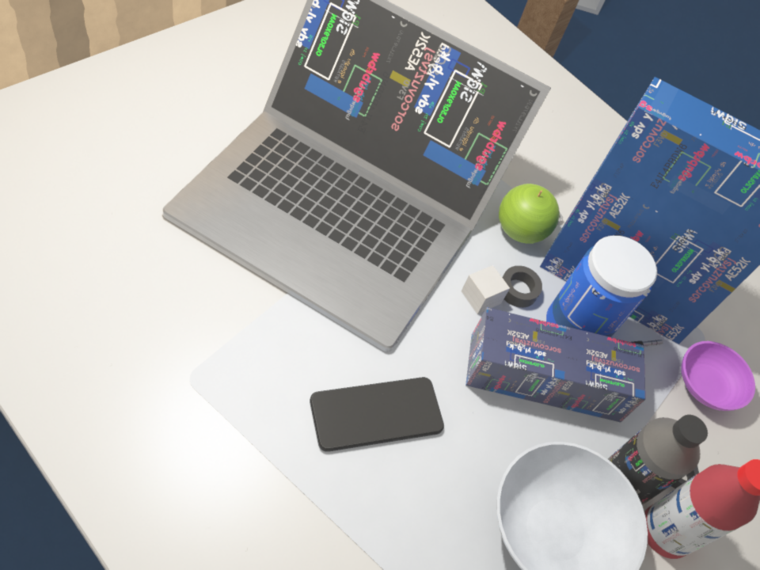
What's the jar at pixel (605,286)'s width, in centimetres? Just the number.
7.8
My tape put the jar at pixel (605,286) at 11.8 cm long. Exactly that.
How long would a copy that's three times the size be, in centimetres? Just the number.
35.4
